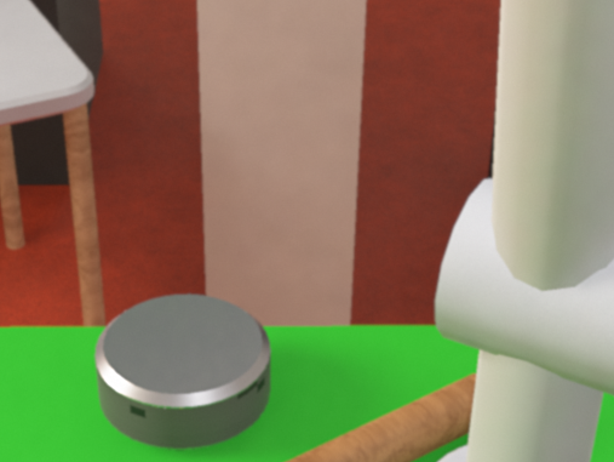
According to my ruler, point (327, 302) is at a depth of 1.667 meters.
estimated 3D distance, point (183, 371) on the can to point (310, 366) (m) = 0.082
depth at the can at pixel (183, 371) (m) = 0.581
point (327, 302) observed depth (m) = 1.667
